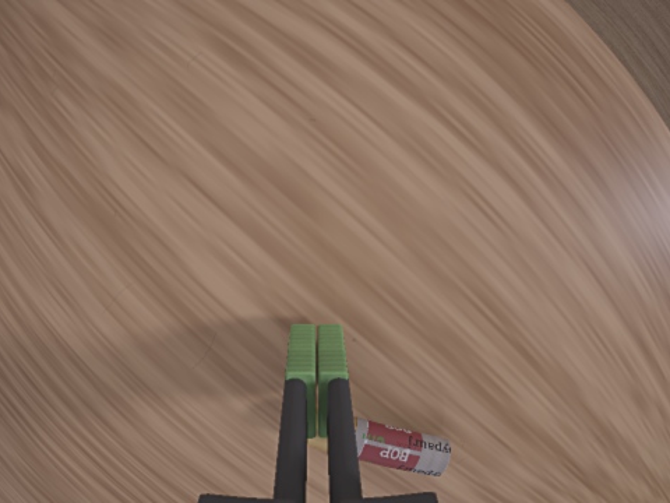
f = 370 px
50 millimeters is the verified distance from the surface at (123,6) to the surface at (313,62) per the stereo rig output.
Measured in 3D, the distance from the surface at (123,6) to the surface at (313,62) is 50 millimeters.
